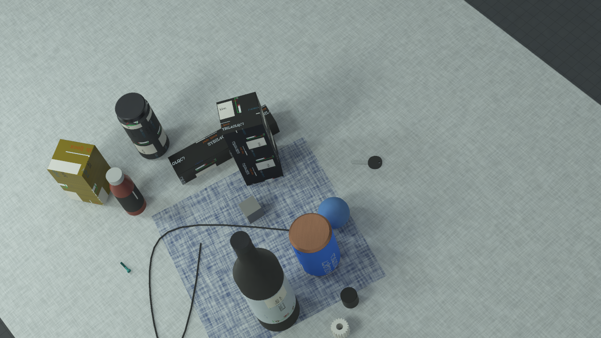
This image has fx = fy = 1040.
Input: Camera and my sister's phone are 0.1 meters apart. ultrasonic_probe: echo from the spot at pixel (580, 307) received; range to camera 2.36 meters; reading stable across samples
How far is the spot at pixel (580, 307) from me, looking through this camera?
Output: 2.36 meters.
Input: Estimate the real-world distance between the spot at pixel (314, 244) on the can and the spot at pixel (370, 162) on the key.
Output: Approx. 0.34 meters.
